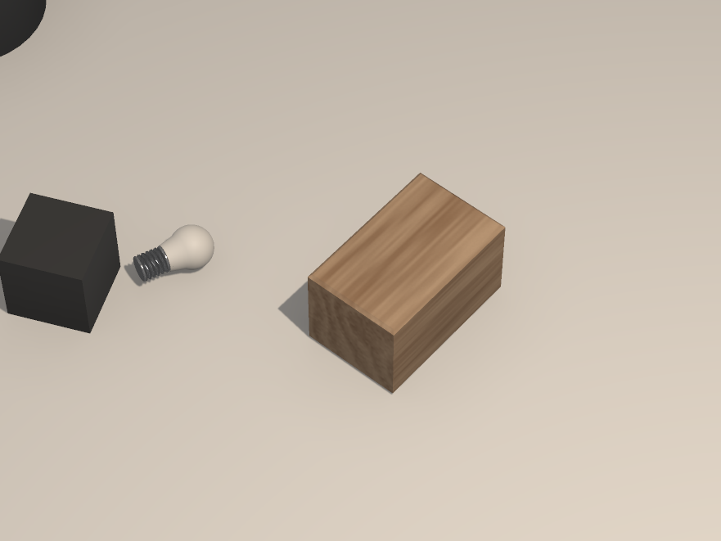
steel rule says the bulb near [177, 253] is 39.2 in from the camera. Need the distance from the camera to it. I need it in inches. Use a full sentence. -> Relative to the camera, the bulb near [177, 253] sits at a depth of 39.2 in.
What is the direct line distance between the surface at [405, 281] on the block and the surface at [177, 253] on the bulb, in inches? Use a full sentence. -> A string stretched from the surface at [405, 281] on the block to the surface at [177, 253] on the bulb would measure 4.1 in.
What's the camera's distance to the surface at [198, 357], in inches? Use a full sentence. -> Measured from the camera, the surface at [198, 357] is 38.7 in away.
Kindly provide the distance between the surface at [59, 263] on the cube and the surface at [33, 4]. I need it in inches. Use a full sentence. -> The vector from the surface at [59, 263] on the cube to the surface at [33, 4] has a length of 6.6 in.
